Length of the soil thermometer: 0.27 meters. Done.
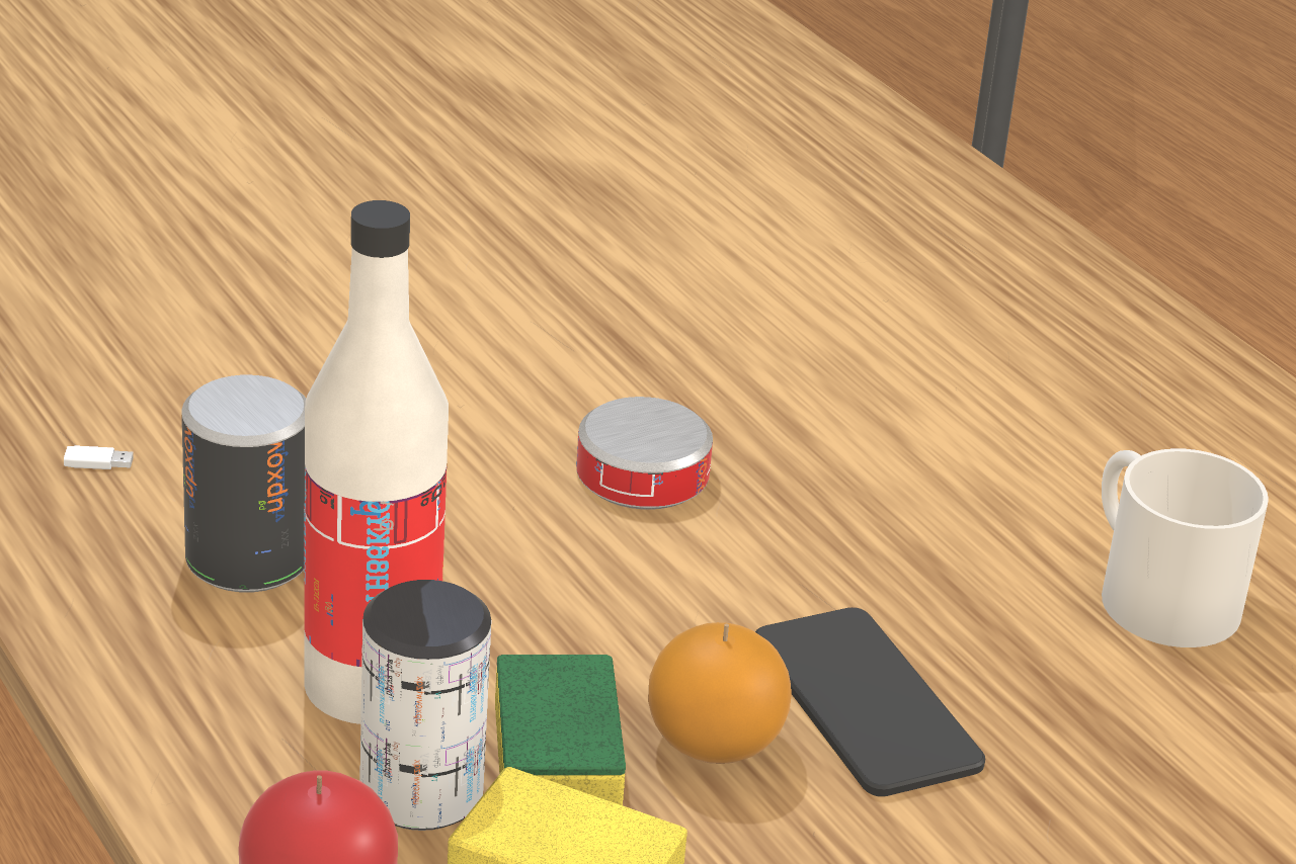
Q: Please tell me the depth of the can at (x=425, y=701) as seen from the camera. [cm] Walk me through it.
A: True size ≈ 13.3 cm
Opposite edges: (421, 830), (427, 580)
Size in pixels = sqrt((427 - 421)^2 + (830 - 580)^2) = 250 px
Focal length ≈ 2790 px
Depth = focal length * true size / size in pixels = 2790 * 13.3 / 250 = 148.4 cm
